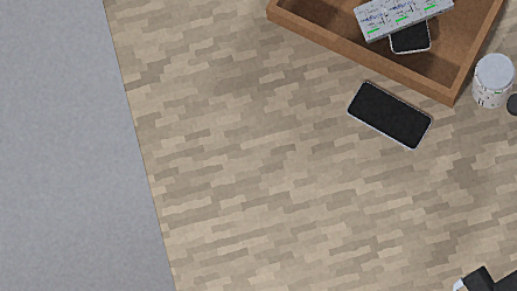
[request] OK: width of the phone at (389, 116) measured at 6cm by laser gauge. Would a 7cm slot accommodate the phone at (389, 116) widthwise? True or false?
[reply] true
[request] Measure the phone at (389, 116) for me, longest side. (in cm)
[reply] 12cm.
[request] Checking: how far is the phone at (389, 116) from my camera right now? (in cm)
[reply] 339cm.
